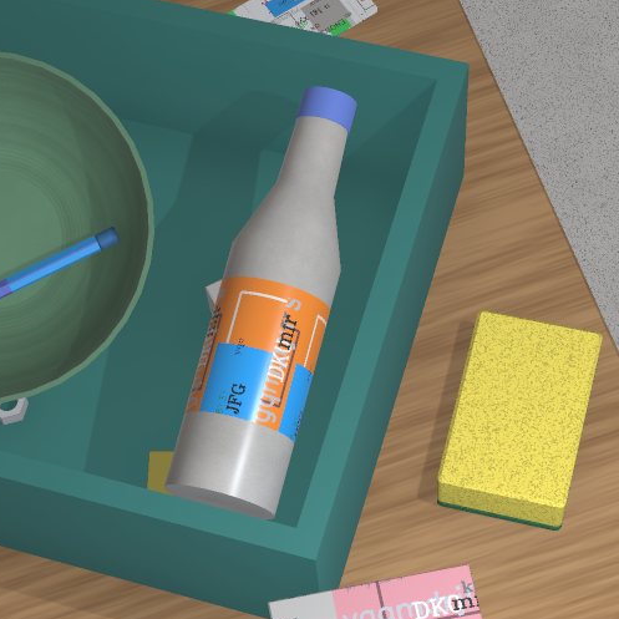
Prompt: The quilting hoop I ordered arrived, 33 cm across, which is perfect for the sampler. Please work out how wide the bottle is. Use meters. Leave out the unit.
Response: 0.059

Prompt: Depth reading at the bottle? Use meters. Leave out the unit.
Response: 1.065

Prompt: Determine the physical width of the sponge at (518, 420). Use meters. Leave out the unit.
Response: 0.07

